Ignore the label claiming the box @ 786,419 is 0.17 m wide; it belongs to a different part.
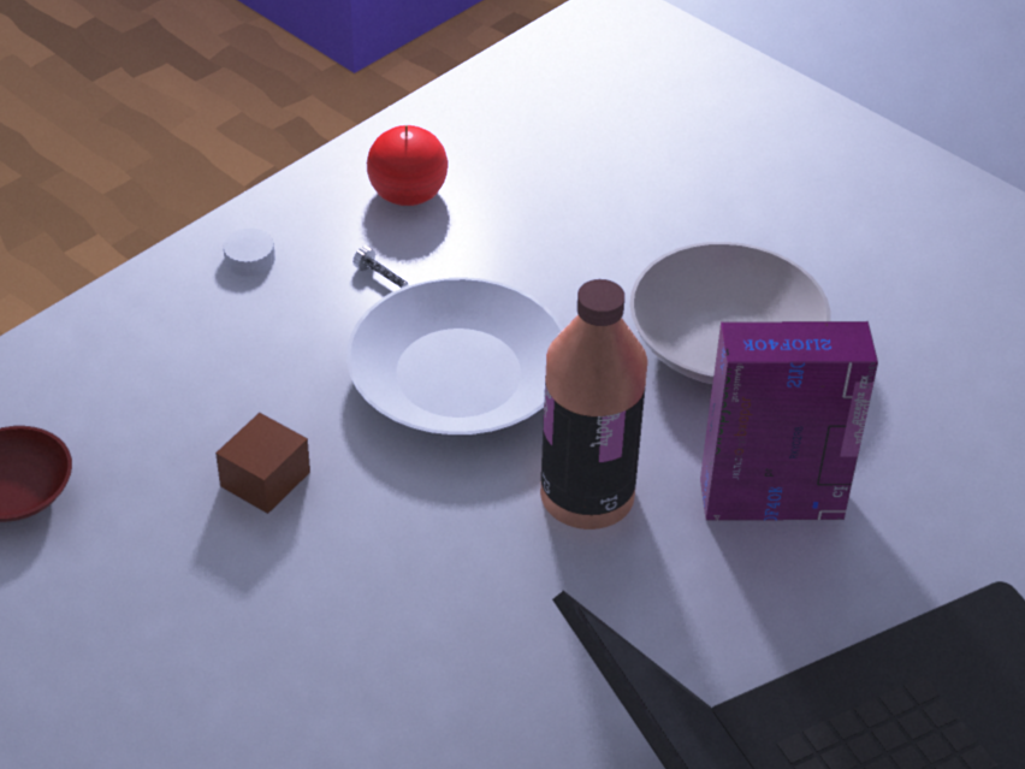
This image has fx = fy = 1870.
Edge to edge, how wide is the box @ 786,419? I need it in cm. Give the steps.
Depth ≈ 123.1 cm
Opposite edges: (707, 421), (865, 421)
Size in pixels = 865 - 707 = 158 px
True size = depth · size in pixels / focal length = 123.1 · 158 / 1870 = 10.4 cm
